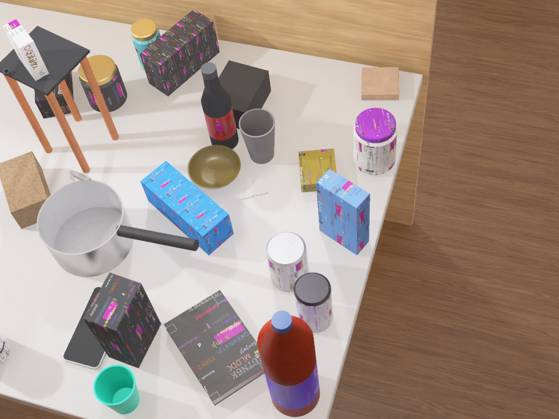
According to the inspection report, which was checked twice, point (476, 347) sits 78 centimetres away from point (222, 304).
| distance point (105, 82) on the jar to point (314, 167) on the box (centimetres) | 42 |
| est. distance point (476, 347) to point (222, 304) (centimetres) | 78 |
